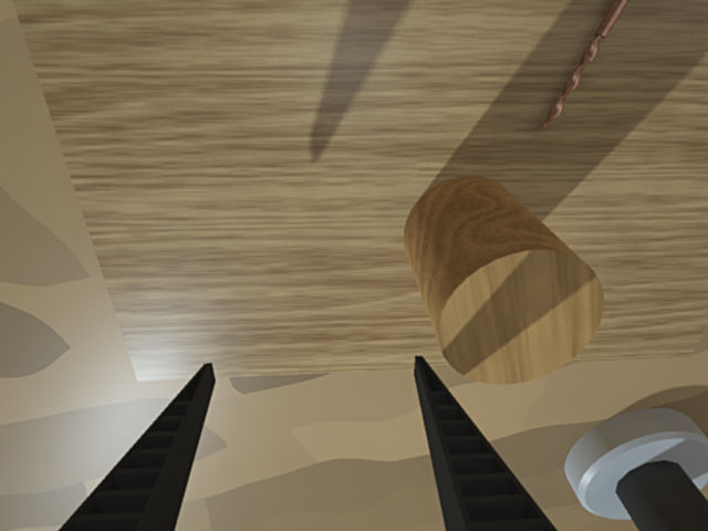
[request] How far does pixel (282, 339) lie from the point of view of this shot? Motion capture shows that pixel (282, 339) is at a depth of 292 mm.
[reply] 292 mm
